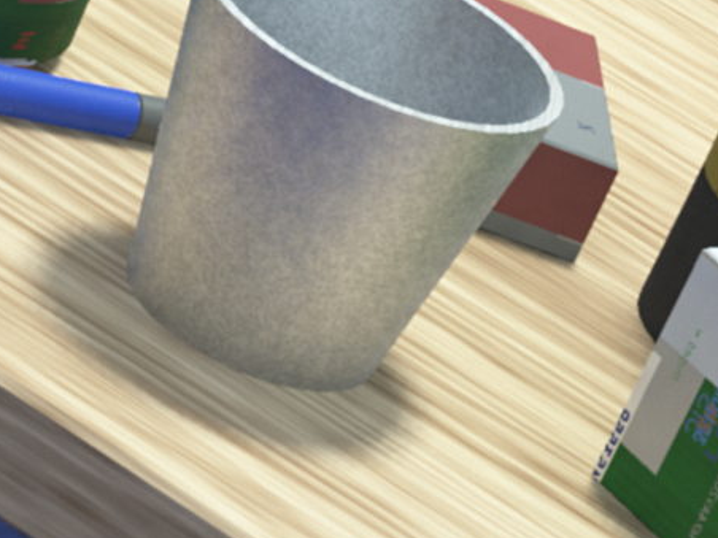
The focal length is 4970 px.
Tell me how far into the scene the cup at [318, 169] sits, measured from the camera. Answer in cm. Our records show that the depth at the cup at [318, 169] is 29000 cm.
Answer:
I think there's been a mix-up: it looks like 105.9 cm, not 29000 cm.
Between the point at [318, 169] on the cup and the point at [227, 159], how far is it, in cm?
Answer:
About 2.2 cm.
